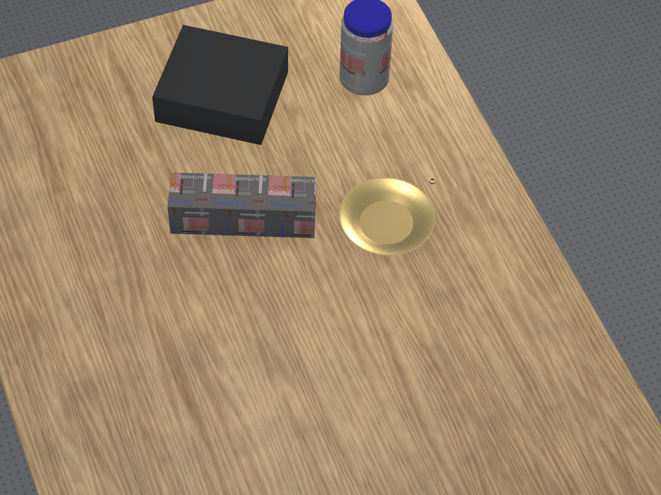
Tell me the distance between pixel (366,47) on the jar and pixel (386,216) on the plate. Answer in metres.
0.26

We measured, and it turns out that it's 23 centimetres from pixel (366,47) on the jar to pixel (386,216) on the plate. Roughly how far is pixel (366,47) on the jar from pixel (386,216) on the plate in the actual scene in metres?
0.23

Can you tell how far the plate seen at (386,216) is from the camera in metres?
2.08

